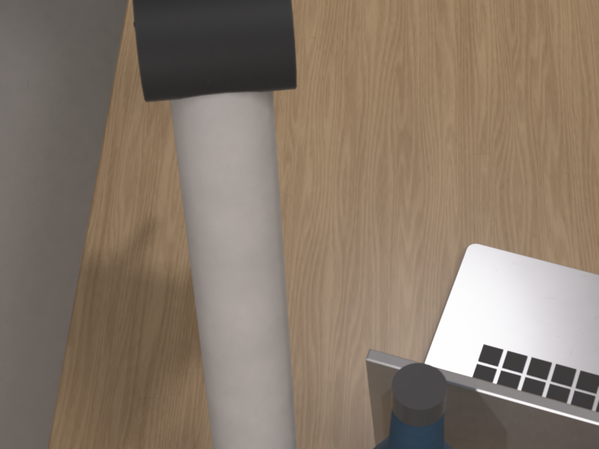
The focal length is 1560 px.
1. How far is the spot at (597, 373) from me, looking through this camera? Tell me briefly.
The spot at (597, 373) sits 46.7 inches from the camera.
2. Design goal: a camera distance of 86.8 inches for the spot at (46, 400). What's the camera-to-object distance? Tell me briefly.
The distance between the lens and the spot at (46, 400) is 89.8 inches.
